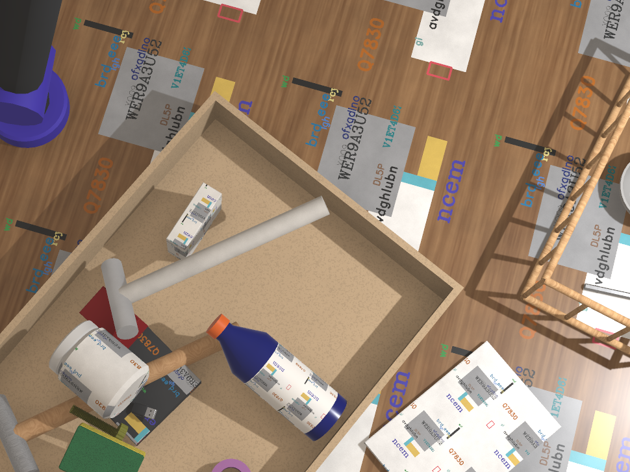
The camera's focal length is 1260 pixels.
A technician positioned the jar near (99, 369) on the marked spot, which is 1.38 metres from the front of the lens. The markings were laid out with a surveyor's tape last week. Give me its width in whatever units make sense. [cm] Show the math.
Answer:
Depth = 138.0 cm (given)
Endpoints: (64, 339), (133, 398)
Span in pixels = √((133 - 64)² + (398 - 339)²) = 91 px
Physical span = depth × span in pixels / focal length = 138.0 × 91 / 1260 = 10.0 cm
